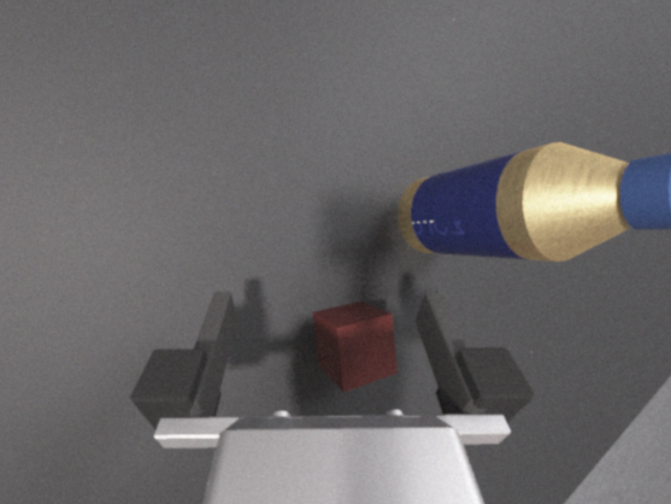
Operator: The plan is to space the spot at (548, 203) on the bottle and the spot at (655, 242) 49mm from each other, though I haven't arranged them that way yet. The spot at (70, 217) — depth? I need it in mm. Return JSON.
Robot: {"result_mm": 136}
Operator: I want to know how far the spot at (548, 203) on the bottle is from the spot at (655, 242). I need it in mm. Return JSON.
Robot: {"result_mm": 438}
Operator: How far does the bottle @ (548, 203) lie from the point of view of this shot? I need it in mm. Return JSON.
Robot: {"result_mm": 135}
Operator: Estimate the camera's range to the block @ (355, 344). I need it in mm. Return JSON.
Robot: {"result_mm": 168}
